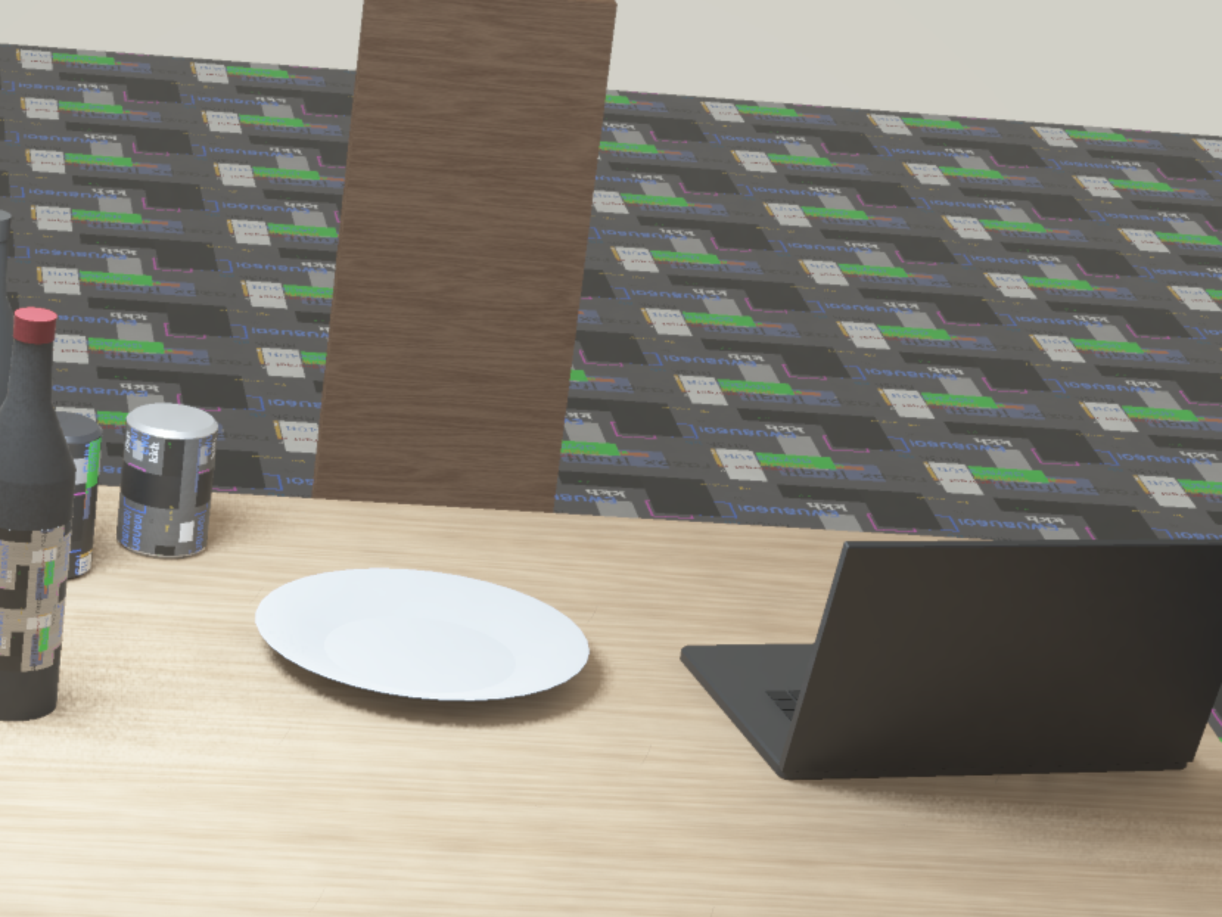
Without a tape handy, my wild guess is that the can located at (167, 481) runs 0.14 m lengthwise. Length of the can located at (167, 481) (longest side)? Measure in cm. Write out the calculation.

Depth ≈ 349.0 cm
Endpoints: (160, 557), (173, 404)
Size in the image = sqrt((173 - 160)^2 + (557 - 404)^2) = 154 px
Focal length ≈ 4330 px
Real size = depth * size in the image / focal length = 349.0 * 154 / 4330 = 12.4 cm
